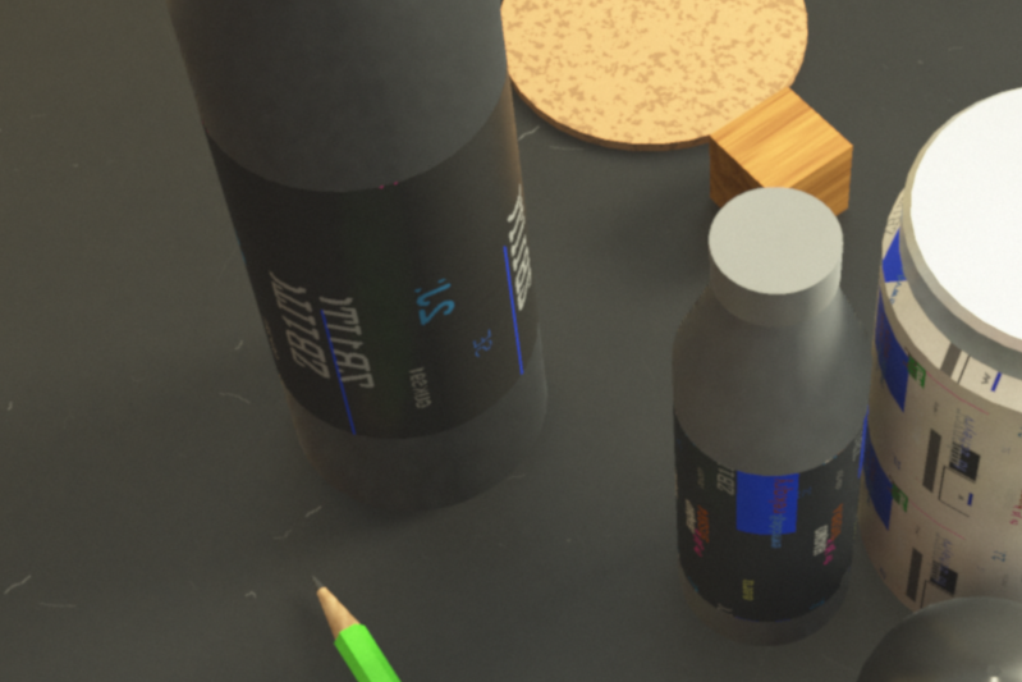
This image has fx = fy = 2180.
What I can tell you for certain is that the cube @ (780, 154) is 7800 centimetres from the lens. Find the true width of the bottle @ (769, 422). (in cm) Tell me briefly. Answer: I'd say 4.7 centimetres.
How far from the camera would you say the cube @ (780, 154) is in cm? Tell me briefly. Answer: Roughly 66.4 centimetres. The 7800 centimetres figure must have the wrong number or unit.
